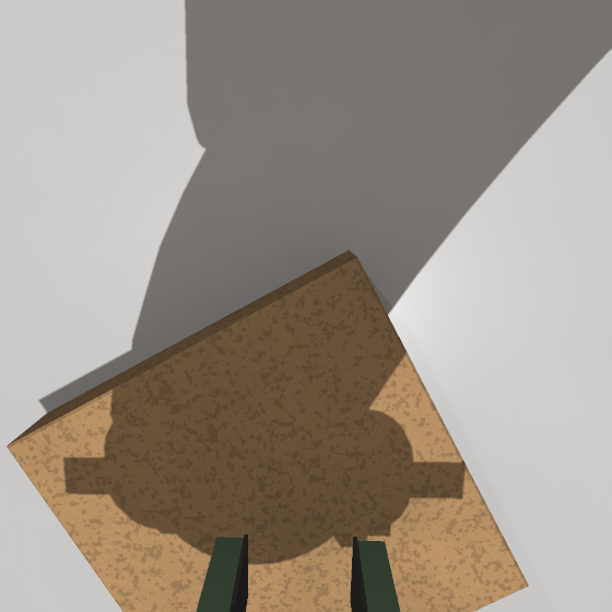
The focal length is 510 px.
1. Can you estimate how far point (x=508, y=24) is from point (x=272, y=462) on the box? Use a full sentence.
In the real scene, point (x=272, y=462) on the box and point (x=508, y=24) are separated by 14.7 cm, point to point.
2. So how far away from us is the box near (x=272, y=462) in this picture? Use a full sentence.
The box near (x=272, y=462) sits 14.9 cm from the camera.
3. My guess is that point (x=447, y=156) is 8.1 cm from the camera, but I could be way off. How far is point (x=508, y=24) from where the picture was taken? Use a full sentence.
The range from the camera to point (x=508, y=24) is 15.2 cm.
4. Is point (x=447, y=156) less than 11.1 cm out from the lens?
nope
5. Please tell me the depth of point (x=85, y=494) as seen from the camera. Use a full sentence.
The range from the camera to point (x=85, y=494) is 15 cm.
